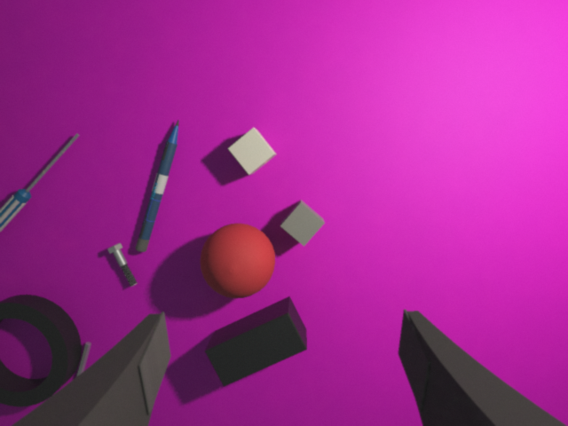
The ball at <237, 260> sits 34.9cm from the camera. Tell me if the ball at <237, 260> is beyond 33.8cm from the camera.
Yes.
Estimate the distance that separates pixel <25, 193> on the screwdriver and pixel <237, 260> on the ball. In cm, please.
Around 24.2cm.
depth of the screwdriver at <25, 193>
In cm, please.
Around 41.1cm.
